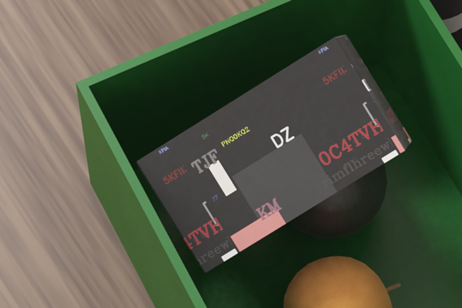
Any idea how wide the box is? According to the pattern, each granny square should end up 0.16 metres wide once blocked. 0.07 metres or so.
